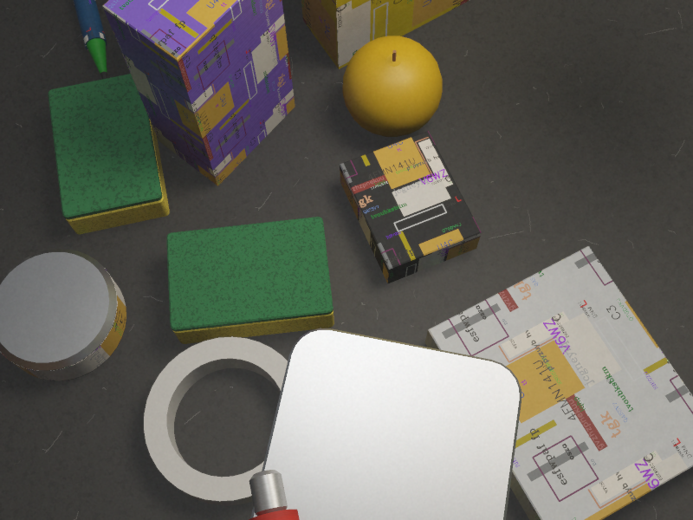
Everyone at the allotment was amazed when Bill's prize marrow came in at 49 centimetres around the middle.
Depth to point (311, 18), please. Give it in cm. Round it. 68
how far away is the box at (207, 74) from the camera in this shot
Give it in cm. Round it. 54
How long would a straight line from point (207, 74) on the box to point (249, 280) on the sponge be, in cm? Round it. 14
